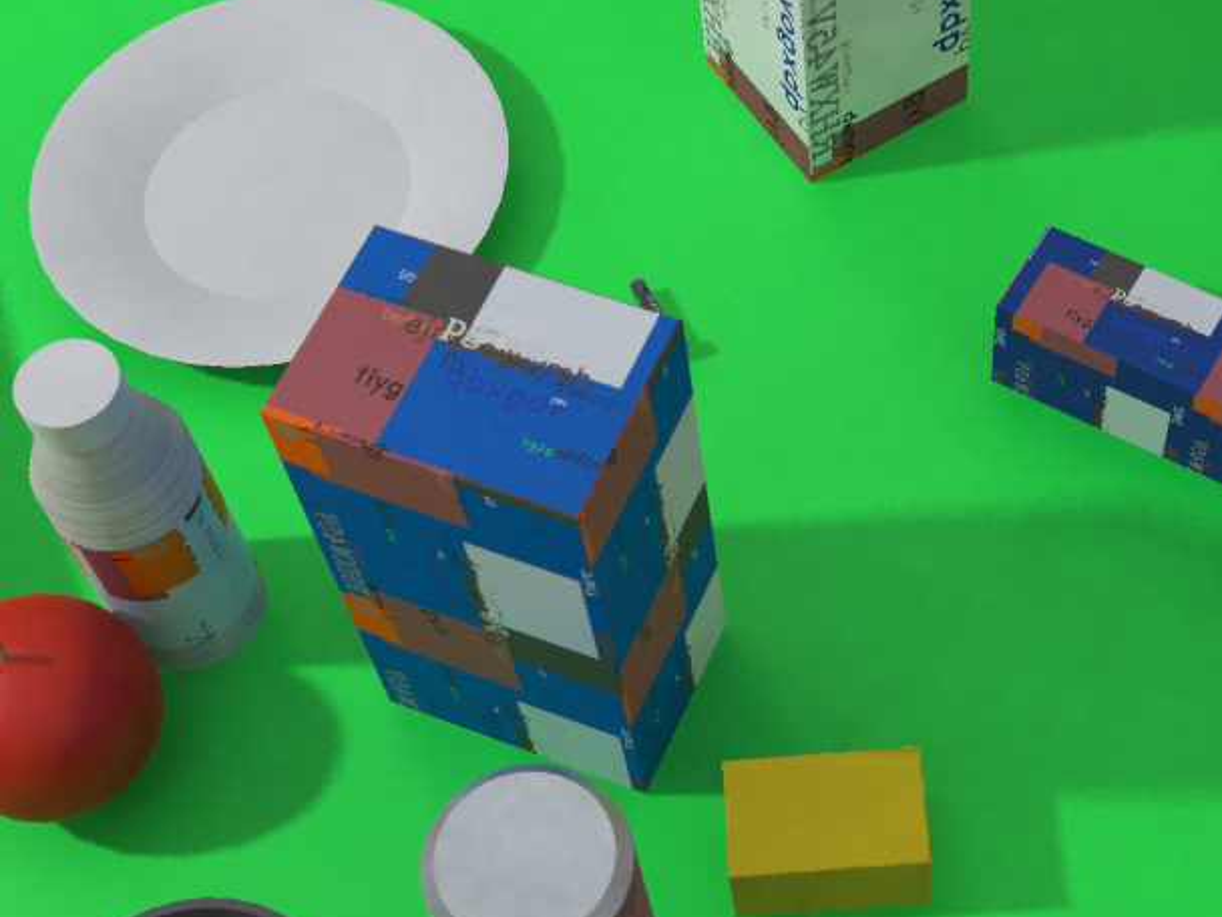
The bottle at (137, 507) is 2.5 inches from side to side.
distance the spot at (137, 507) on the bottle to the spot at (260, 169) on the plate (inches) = 11.6
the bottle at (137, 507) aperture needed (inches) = 2.5
